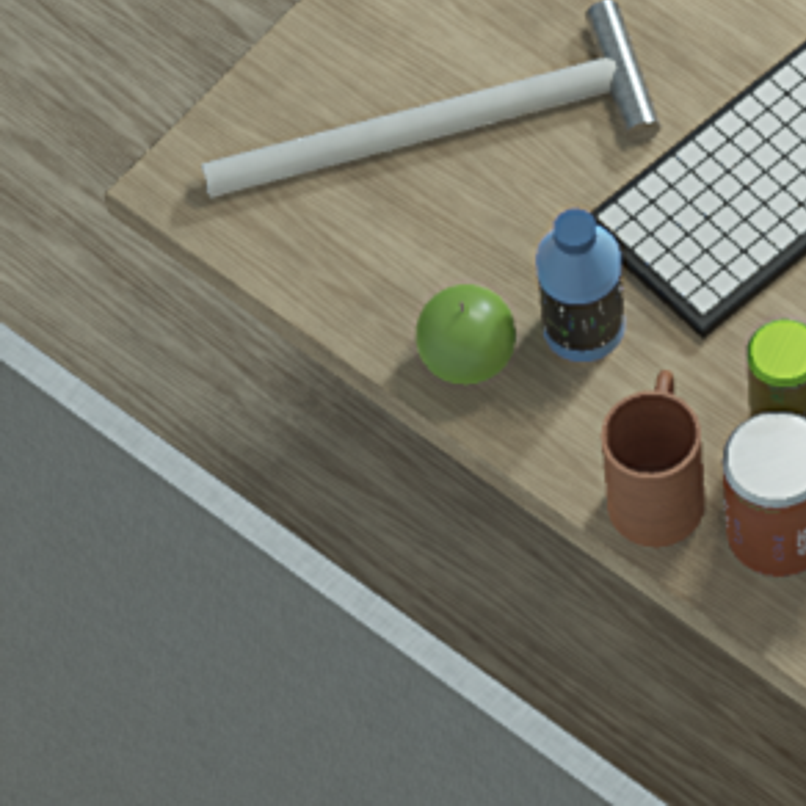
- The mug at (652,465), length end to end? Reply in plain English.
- The true length of the mug at (652,465), not its pixel size, is 0.11 meters.
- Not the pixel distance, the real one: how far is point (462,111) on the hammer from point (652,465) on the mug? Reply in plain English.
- Measured in 3D, the distance from point (462,111) on the hammer to point (652,465) on the mug is 0.32 meters.
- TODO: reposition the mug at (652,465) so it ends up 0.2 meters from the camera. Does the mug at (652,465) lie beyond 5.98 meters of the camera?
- no
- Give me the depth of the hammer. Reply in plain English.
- The z-distance from the camera to the hammer is 4.03 meters.
